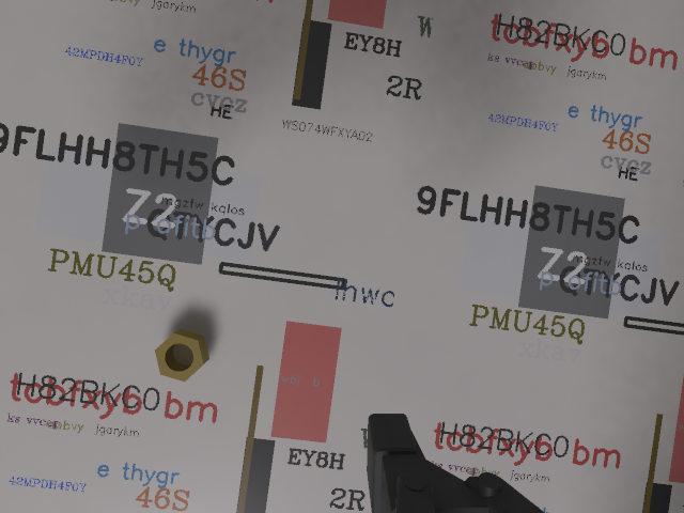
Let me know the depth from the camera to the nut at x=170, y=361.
Roughly 188 mm
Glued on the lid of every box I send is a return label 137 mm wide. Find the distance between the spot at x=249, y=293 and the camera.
Roughly 195 mm
